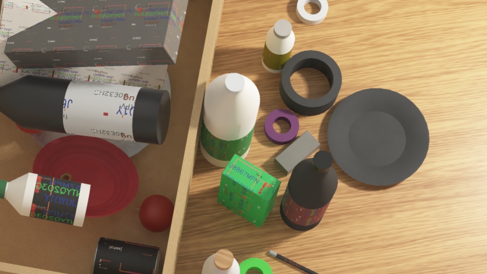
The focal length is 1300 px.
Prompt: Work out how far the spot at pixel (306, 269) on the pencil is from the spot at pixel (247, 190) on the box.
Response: 0.2 meters.

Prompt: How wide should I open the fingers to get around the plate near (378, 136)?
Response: 0.2 meters.

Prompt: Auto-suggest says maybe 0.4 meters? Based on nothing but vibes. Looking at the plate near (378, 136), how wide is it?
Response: 0.2 meters.

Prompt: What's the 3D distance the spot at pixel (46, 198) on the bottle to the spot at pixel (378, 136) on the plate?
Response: 0.6 meters.

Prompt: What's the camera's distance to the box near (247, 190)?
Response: 2.1 meters.

